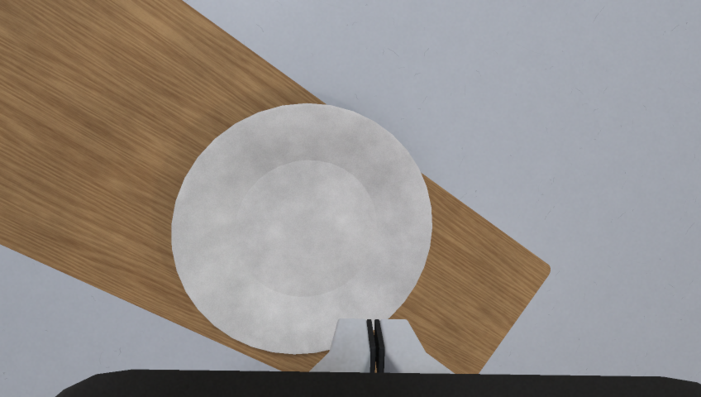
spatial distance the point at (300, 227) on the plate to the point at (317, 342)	11 cm.
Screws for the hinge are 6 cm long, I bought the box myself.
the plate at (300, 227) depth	37 cm.
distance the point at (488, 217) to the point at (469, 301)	10 cm.
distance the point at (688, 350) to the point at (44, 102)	78 cm.
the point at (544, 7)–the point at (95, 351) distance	53 cm.
